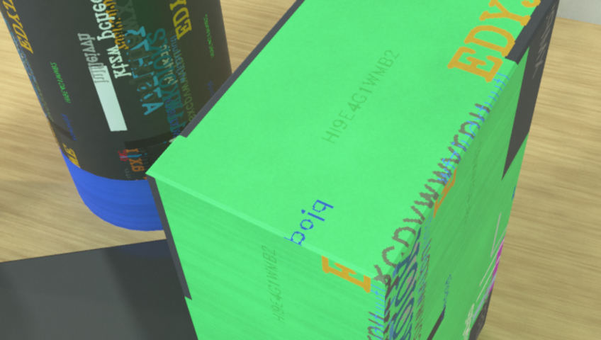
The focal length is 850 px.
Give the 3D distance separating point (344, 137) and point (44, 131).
Approx. 29.8 cm
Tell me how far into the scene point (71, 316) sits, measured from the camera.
Approx. 37.8 cm
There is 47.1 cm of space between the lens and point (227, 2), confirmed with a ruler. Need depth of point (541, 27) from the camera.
Approx. 20.2 cm
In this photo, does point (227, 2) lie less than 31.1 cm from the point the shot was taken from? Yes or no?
No
